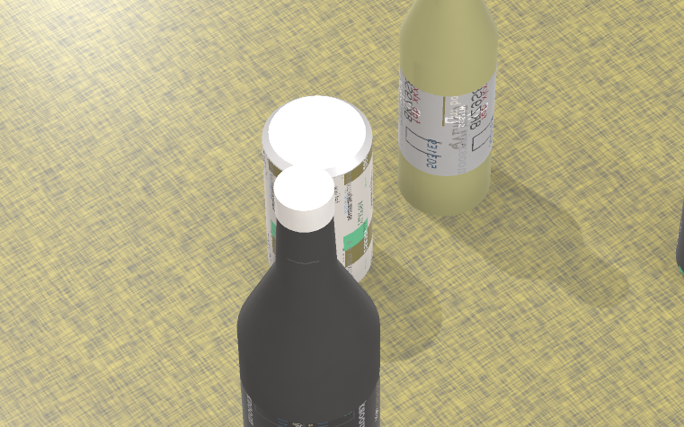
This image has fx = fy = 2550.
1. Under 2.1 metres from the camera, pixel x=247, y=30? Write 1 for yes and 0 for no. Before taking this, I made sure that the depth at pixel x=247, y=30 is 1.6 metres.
1
